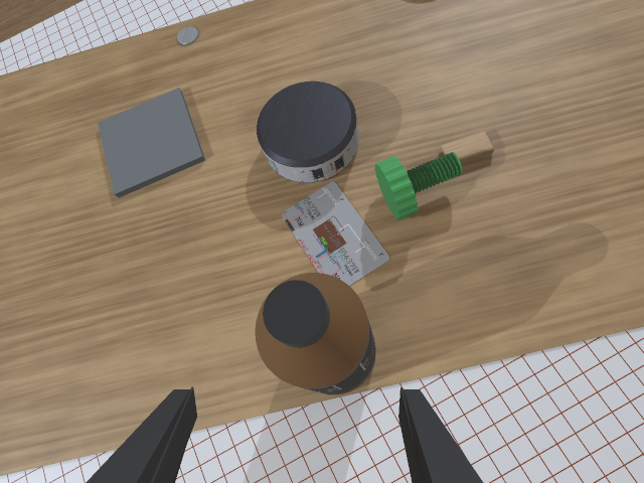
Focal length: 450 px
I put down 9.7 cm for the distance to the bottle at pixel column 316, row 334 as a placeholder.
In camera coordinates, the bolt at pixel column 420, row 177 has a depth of 34.3 cm.
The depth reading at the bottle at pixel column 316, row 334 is 20.5 cm.
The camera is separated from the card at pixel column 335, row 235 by 37 cm.
